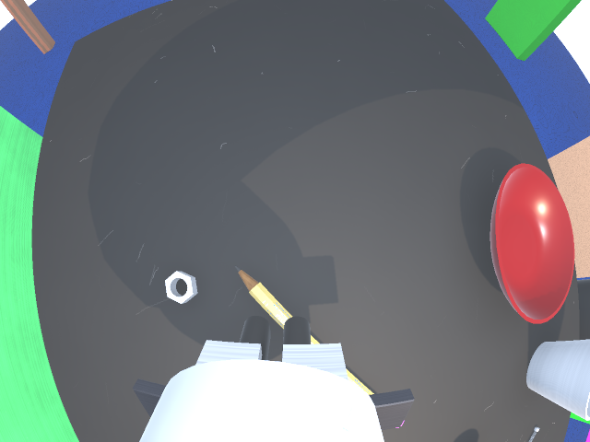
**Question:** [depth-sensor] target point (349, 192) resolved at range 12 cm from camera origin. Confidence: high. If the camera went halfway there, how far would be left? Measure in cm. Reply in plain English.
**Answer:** That comes to 6 centimetres.

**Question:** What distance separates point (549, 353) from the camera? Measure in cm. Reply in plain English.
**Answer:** Depth: 9.2 centimetres.

